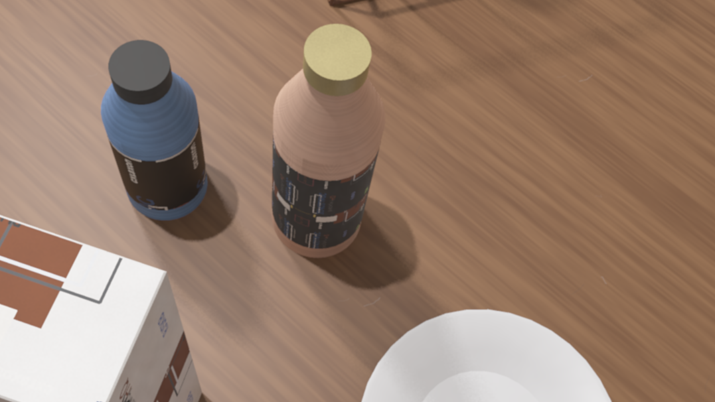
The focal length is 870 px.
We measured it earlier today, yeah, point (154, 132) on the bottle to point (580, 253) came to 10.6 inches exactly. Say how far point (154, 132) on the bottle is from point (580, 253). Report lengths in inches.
10.6 inches
